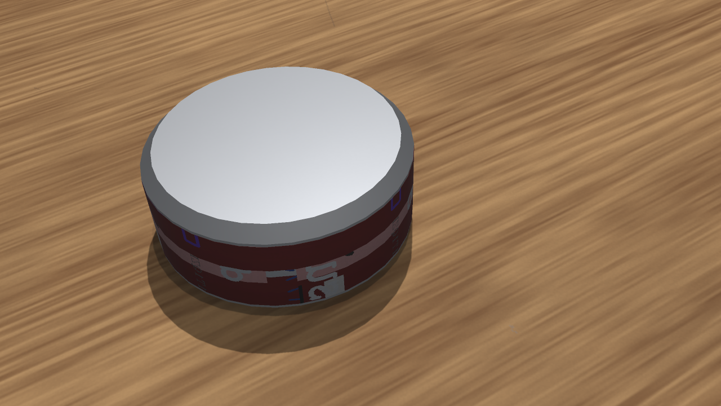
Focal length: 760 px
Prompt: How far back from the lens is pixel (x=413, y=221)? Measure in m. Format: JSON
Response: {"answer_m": 0.26}

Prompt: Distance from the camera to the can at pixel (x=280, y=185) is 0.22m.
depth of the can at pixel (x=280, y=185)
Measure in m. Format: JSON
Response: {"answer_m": 0.22}

